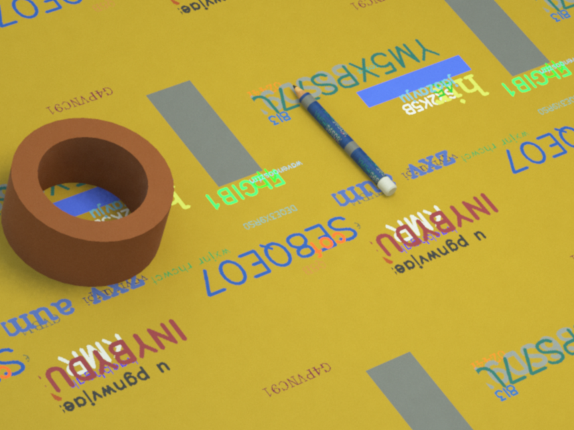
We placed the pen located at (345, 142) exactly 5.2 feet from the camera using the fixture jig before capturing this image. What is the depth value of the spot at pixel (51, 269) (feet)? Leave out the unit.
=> 4.8
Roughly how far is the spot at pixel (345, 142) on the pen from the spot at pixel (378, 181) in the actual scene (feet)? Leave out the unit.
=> 0.1
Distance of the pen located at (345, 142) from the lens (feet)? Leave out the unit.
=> 5.2
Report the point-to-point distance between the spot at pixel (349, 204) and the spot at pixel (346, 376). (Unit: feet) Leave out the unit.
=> 0.4
